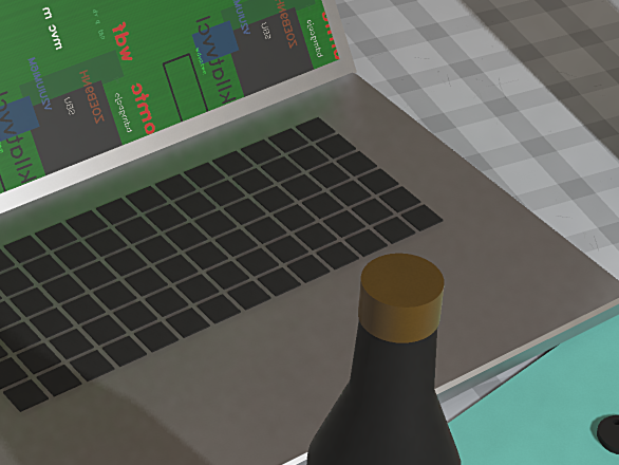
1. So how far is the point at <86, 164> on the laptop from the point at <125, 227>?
approximately 5.3 cm
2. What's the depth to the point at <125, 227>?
approximately 112.9 cm
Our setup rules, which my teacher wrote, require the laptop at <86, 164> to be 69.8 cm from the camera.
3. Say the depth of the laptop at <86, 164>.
approximately 116.1 cm
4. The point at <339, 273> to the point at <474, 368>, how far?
approximately 9.6 cm
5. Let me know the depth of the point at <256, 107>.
approximately 121.7 cm
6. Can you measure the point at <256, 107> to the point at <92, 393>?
approximately 25 cm
